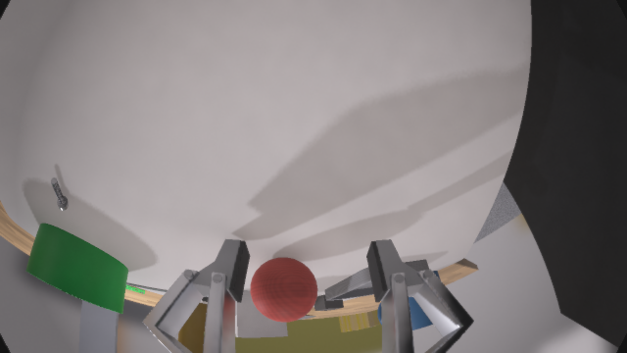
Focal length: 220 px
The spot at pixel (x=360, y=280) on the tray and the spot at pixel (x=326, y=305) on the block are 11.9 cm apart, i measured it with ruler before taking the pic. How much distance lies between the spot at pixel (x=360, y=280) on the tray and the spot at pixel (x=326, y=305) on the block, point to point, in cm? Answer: 11.9 cm
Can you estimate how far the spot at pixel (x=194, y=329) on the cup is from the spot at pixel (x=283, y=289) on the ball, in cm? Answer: I get 29.2 cm.
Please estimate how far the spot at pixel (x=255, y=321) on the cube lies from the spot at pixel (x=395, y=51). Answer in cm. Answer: Straight line: 25 cm.
